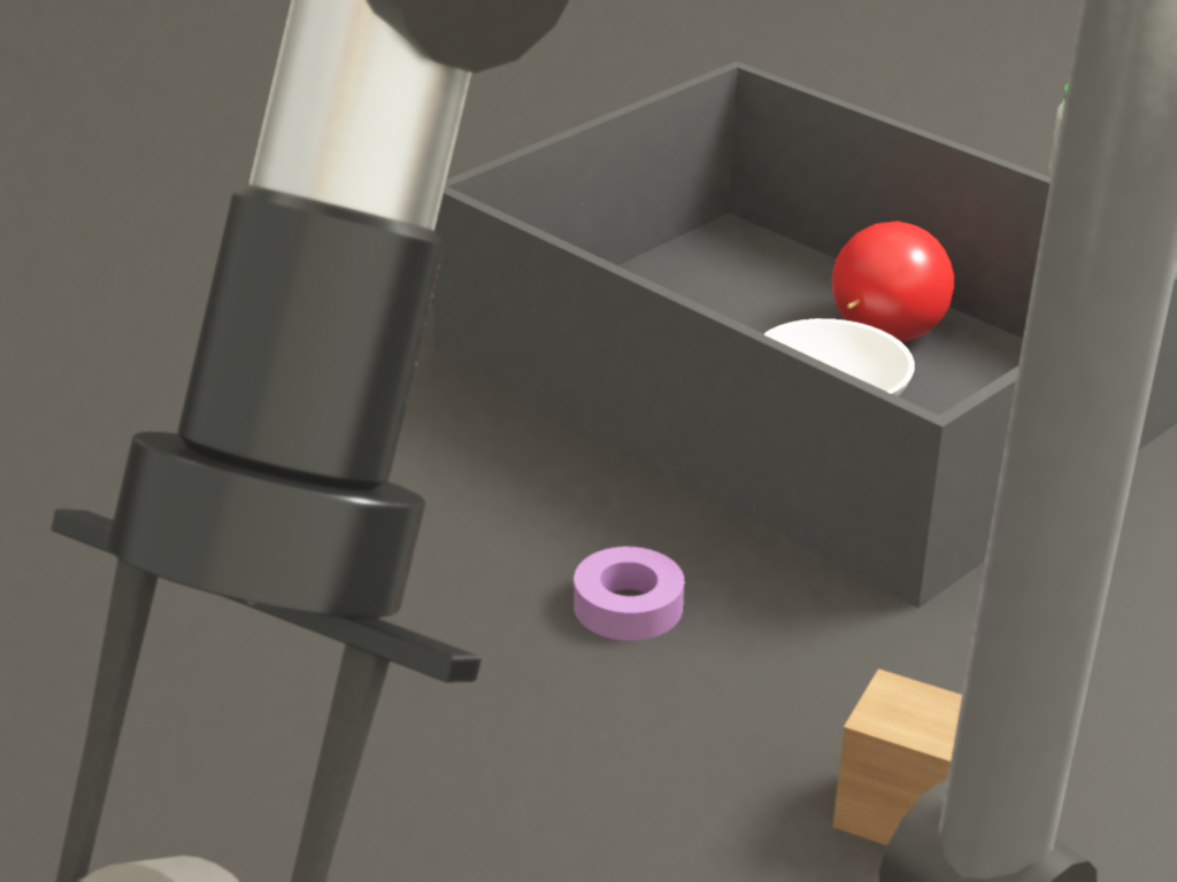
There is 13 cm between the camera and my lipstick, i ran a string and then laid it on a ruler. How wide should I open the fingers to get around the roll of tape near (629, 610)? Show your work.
Depth ≈ 111.9 cm
Edge pixels: (574, 593), (683, 593)
Span in pixels = 683 - 574 = 109 px
Focal length ≈ 2050 px
Physical span = depth * span in pixels / focal length = 111.9 * 109 / 2050 = 5.9 cm
